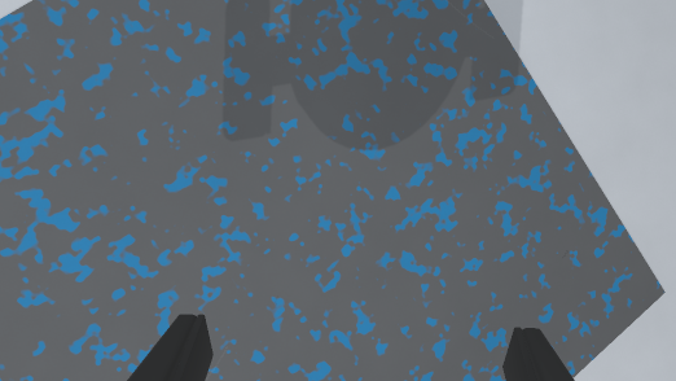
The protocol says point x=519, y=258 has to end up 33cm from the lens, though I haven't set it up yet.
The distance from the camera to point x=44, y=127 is 21cm.
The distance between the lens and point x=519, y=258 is 25cm.
